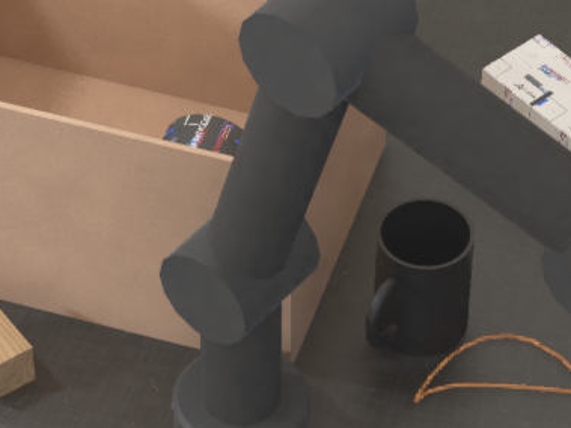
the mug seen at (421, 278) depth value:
2.24 m
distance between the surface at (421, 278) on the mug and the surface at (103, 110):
0.38 m
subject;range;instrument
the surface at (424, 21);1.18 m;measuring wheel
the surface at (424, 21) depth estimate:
1.18 m
